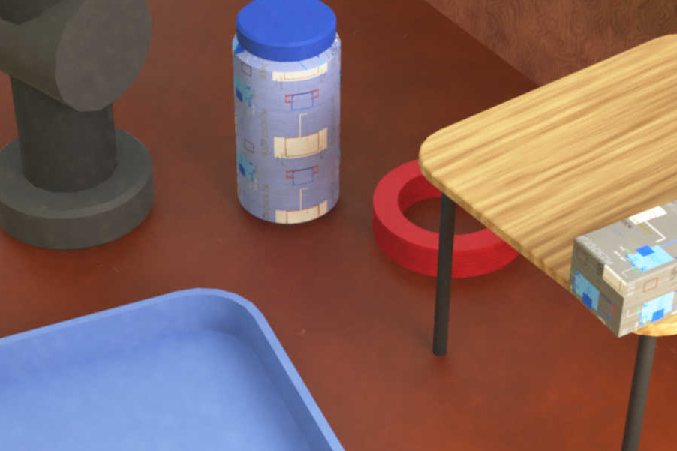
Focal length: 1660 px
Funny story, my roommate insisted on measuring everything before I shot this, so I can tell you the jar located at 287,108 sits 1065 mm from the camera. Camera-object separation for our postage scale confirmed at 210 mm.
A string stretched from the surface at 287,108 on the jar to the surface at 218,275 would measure 120 mm.
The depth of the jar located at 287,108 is 1065 mm.
